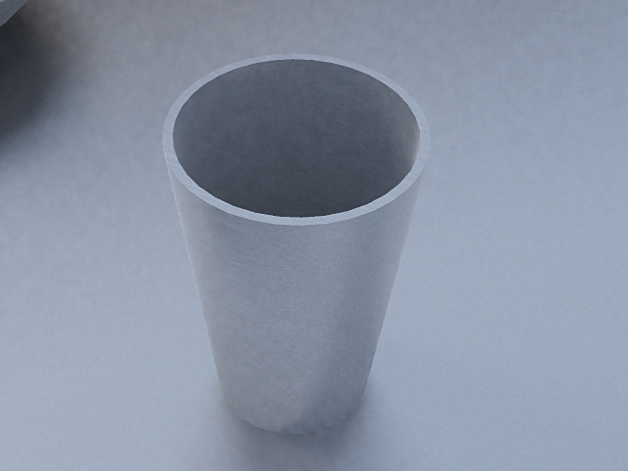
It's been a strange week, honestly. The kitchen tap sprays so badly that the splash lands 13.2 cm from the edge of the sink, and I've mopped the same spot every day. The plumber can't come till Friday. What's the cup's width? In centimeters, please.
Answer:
~6.9 cm
